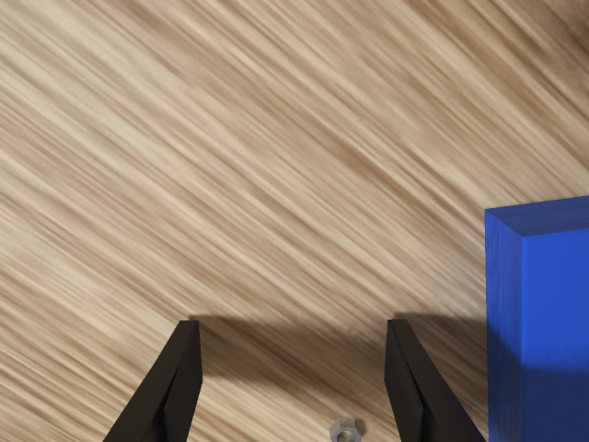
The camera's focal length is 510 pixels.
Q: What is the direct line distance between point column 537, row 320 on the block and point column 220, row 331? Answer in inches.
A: I'd say 3.7 inches.
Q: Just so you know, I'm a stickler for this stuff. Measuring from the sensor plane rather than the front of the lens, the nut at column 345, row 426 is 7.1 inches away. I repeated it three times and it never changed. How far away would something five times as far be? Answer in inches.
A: Going by the figure you gave, it's 35.5 inches.
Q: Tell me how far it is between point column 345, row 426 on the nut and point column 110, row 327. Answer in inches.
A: 3.5 inches
